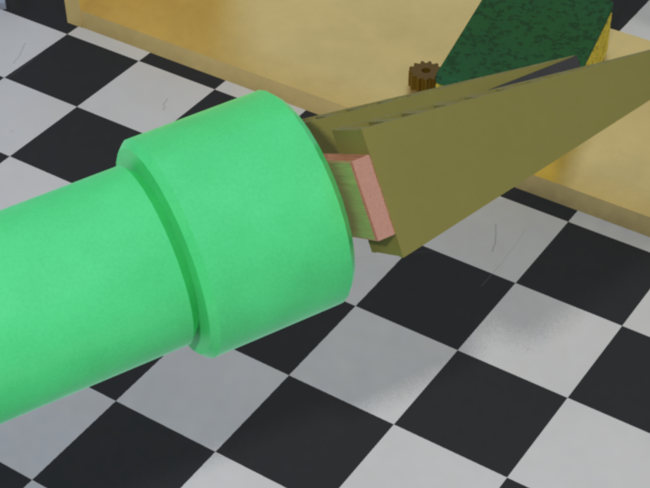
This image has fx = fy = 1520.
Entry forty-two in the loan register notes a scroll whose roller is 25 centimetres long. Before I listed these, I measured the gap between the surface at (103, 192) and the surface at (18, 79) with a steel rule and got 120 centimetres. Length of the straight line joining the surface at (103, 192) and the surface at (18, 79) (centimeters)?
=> 120
